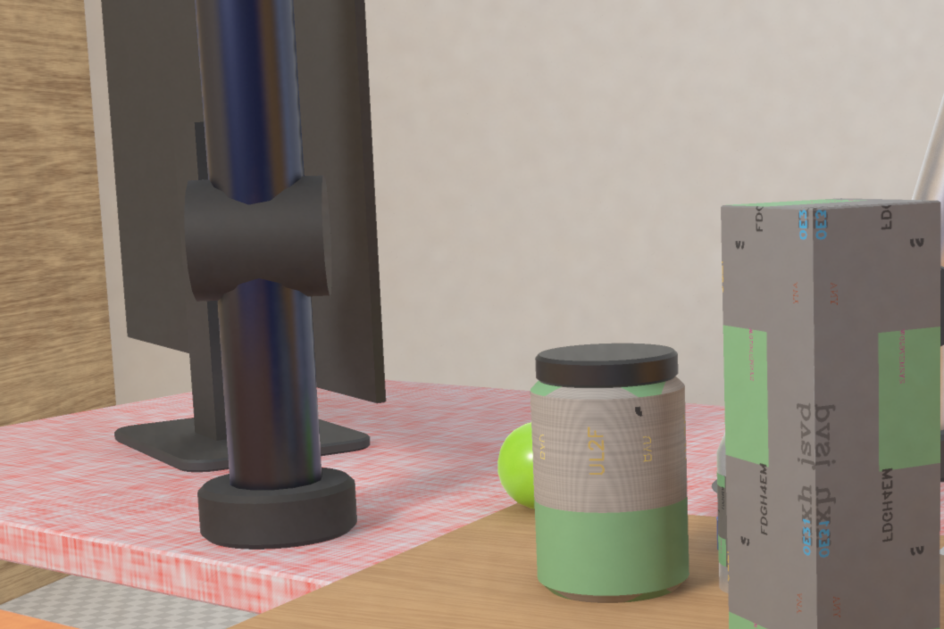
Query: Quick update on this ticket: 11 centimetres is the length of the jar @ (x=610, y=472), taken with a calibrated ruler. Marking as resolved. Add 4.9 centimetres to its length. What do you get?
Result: 15.9 centimetres
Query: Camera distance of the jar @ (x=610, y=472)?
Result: ~65.8 centimetres
